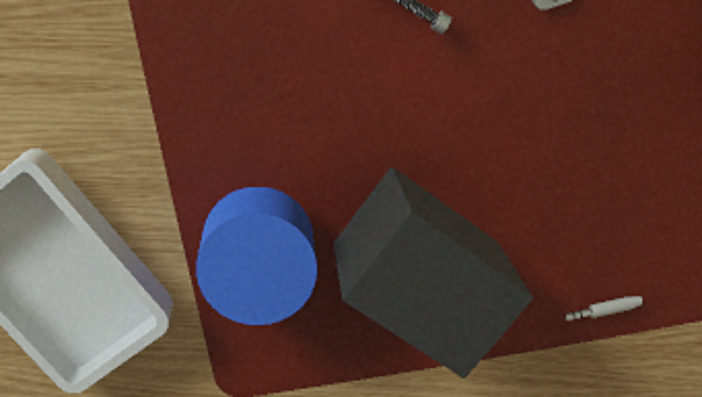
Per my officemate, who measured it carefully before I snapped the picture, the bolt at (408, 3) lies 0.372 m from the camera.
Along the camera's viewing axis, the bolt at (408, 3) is 0.372 m out.
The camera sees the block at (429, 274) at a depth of 0.349 m.
